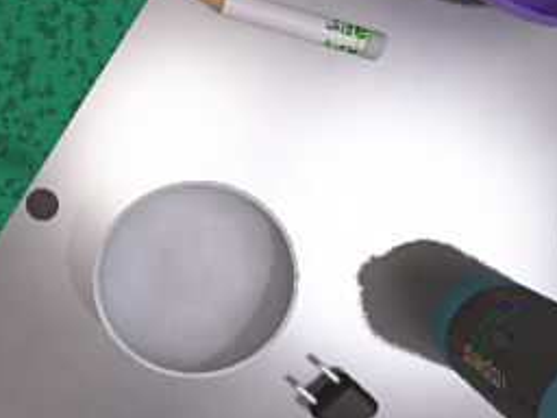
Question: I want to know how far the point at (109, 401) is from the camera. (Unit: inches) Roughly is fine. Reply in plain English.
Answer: The camera is separated from the point at (109, 401) by 14 inches.

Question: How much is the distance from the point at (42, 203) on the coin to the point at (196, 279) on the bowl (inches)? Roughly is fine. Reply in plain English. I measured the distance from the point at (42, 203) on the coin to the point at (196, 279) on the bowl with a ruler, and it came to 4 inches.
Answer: Taking depth into account, the point at (42, 203) on the coin and the point at (196, 279) on the bowl are 4 inches apart.

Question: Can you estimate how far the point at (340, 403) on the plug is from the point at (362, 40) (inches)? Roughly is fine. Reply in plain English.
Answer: From the point at (340, 403) on the plug to the point at (362, 40) it is 8 inches.

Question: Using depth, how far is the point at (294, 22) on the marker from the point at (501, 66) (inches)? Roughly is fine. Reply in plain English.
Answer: From the point at (294, 22) on the marker to the point at (501, 66) it is 5 inches.

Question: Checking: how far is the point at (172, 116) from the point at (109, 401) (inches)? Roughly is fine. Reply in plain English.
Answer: The distance from the point at (172, 116) to the point at (109, 401) is 7 inches.

